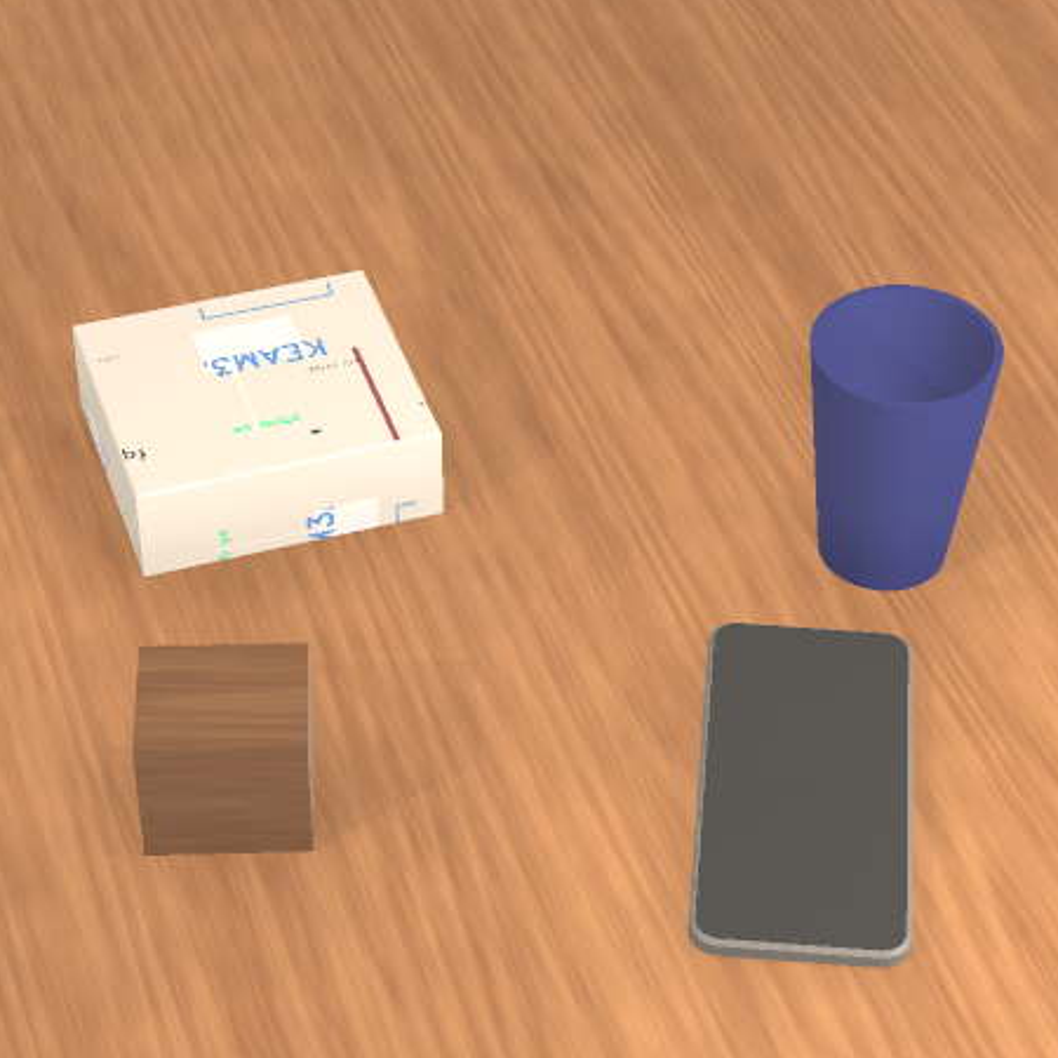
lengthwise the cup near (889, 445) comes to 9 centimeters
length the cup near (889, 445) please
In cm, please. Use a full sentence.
The overall length of the cup near (889, 445) works out to 9 centimeters.
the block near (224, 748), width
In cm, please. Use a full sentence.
The width across the block near (224, 748) works out to 5 centimeters.
